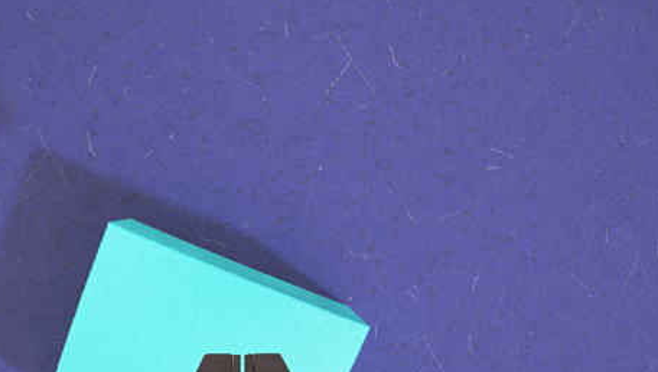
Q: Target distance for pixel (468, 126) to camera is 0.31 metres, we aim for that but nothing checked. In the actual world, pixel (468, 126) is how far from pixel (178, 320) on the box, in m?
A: Roughly 0.19 metres
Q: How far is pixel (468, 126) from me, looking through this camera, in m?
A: Roughly 0.27 metres
